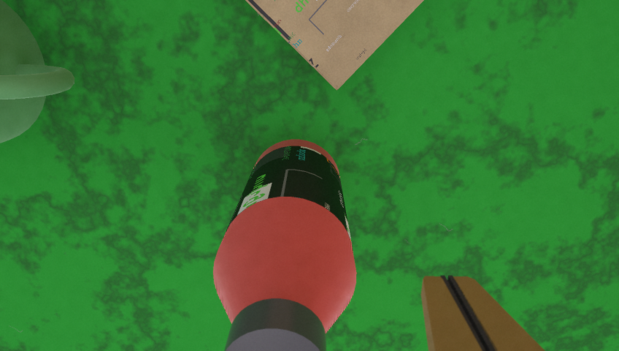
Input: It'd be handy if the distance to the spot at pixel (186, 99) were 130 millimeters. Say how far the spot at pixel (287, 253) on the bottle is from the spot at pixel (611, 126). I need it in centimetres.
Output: 22.2 cm
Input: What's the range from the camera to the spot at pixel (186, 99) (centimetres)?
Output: 23.9 cm
